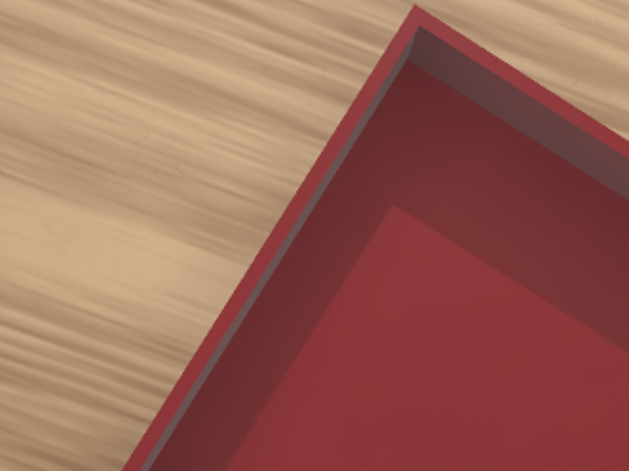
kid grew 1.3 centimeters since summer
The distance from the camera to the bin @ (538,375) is 27.2 centimeters.
